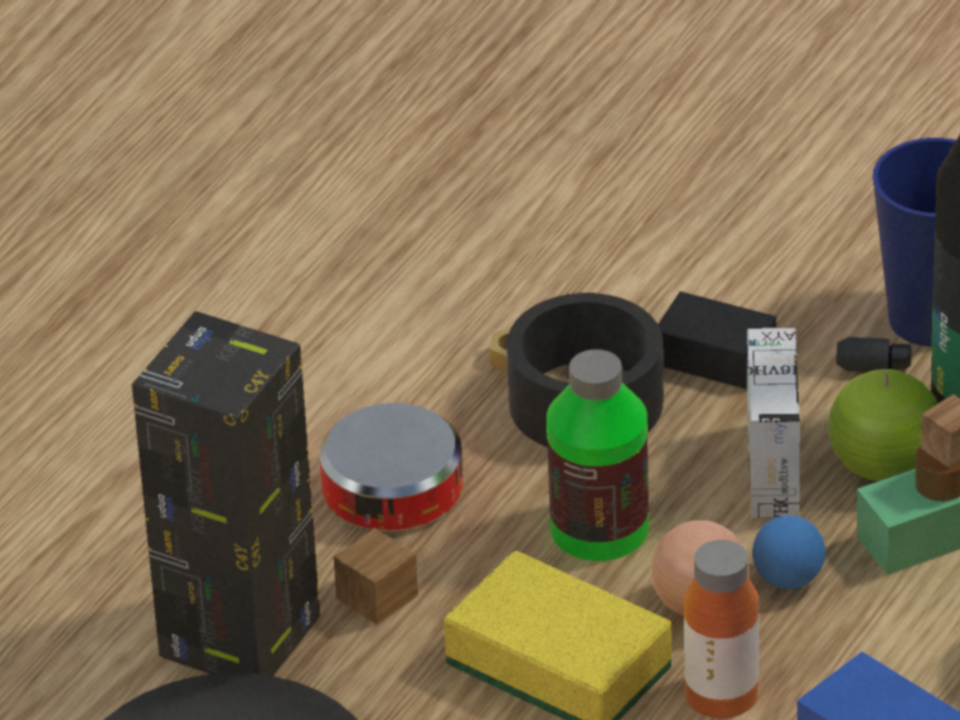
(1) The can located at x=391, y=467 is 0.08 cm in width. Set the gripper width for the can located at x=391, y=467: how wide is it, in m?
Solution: 0.08 cm can't be right. It looks like about 0.08 m.
